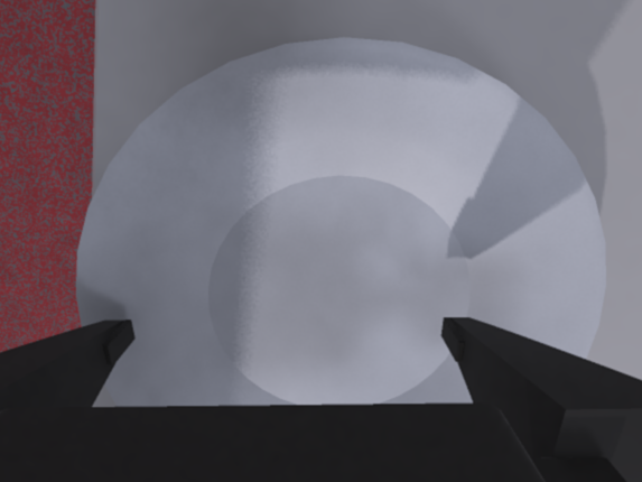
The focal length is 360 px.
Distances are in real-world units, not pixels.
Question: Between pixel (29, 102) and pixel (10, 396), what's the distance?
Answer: I get 48 inches.

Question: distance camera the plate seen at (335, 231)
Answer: I'd estimate 5 inches.

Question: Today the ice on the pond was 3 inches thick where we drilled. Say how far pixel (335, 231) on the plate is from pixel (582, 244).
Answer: That's roughly 3 inches.

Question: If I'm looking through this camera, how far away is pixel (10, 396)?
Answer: I'd say 3 inches.

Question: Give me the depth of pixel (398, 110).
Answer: Maybe 4 inches.

